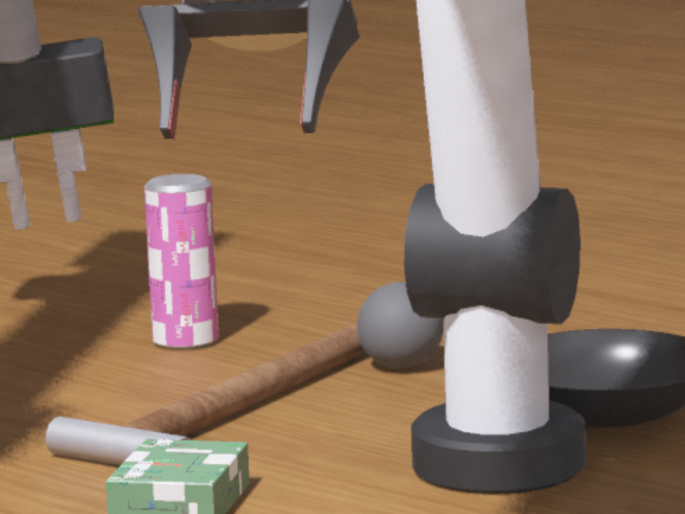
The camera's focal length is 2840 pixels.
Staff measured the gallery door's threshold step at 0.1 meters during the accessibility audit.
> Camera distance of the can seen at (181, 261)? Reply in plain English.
It's 2.24 meters away.
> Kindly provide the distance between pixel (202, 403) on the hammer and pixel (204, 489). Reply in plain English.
I get 0.21 meters.
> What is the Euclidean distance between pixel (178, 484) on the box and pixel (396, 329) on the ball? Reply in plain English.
0.36 meters or so.
